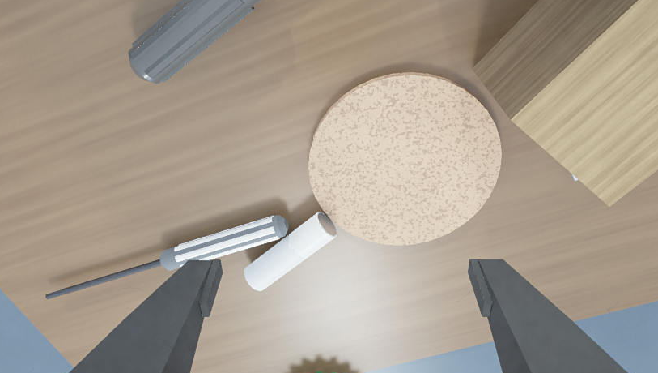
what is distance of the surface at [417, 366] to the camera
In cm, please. about 29.8 cm
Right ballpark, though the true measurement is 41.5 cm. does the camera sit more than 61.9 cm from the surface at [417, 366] no
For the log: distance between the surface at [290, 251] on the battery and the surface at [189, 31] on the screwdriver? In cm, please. about 15 cm
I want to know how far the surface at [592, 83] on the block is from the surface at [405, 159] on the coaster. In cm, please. about 11.9 cm
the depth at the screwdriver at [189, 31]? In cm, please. about 25 cm
